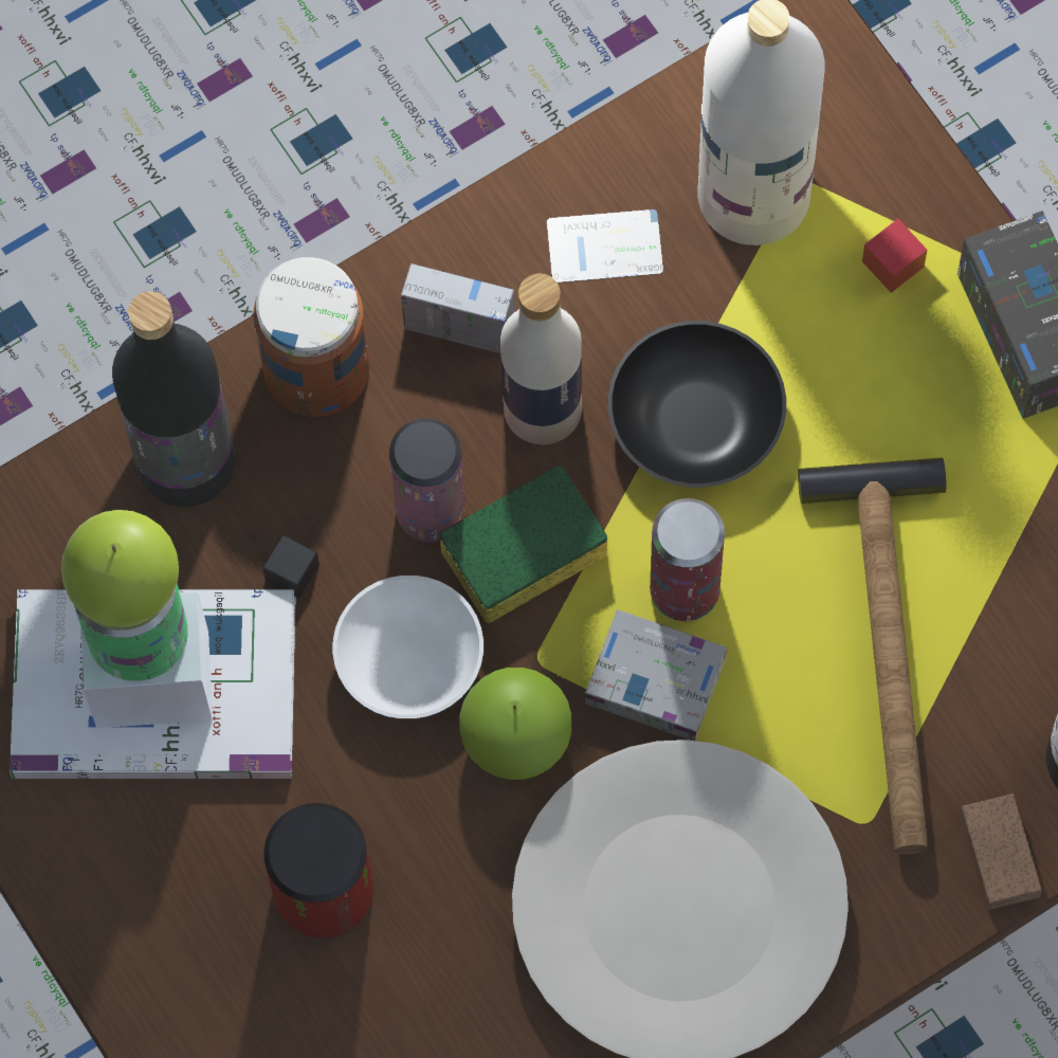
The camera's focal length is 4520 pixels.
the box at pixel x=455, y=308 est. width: 0.3 feet.
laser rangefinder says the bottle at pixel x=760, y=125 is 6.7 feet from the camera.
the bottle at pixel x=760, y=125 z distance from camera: 6.7 feet.
